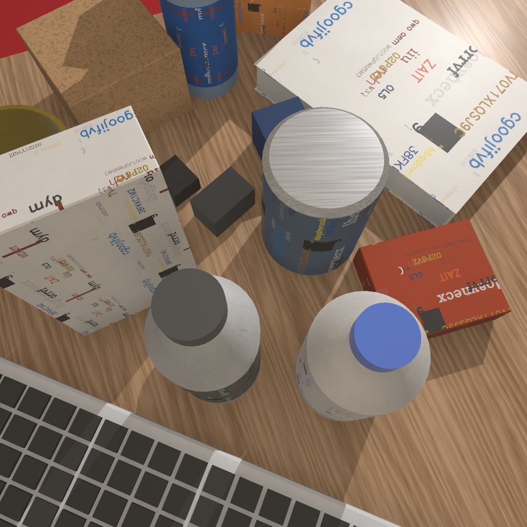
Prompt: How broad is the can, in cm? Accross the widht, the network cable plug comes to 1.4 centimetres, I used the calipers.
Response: 6.9 centimetres

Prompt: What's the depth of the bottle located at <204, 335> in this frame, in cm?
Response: 19.2 centimetres

